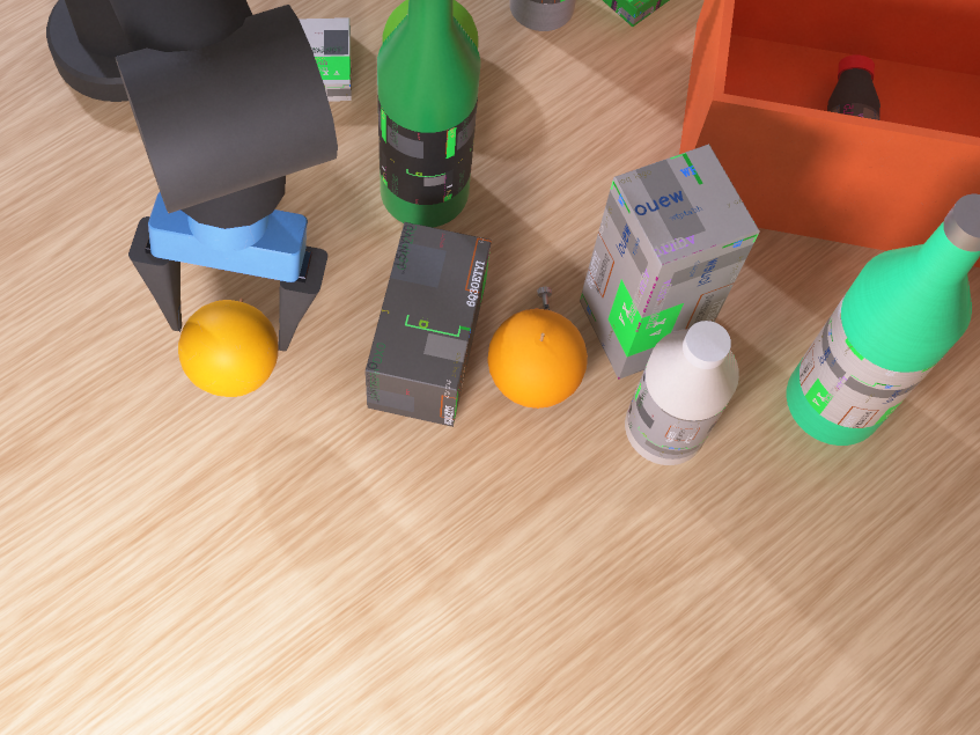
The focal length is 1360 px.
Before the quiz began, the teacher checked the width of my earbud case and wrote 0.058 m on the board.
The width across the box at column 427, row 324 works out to 0.07 m.
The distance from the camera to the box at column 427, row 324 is 1.02 m.
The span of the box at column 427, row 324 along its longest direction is 0.15 m.
